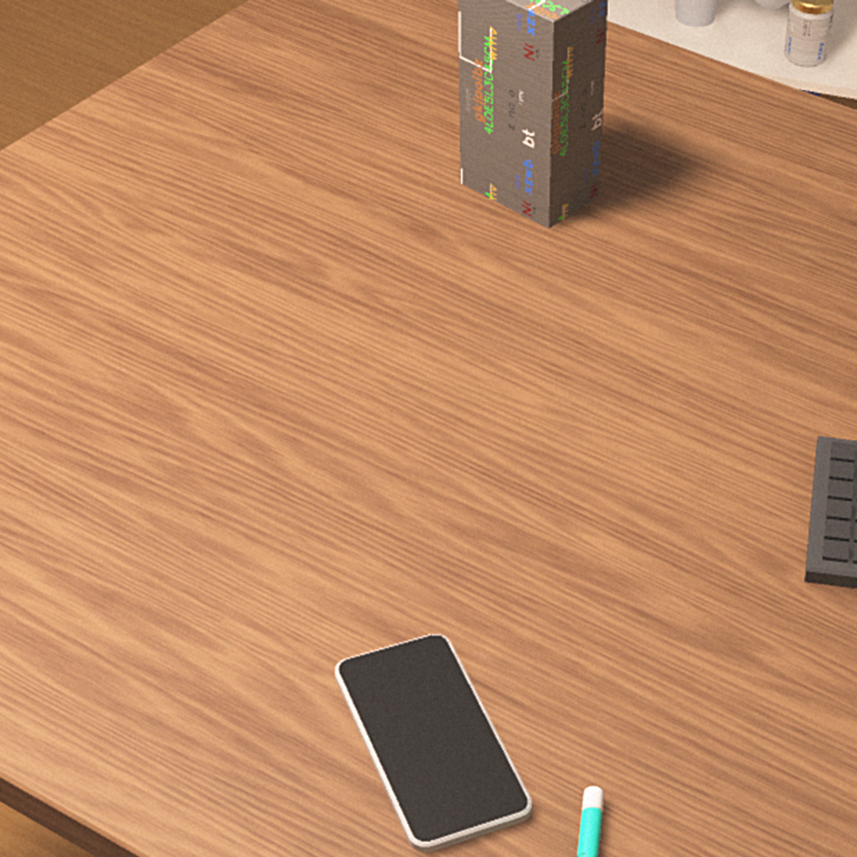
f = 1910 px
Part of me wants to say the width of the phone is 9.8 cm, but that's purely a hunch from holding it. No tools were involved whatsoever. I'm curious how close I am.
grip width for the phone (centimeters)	7
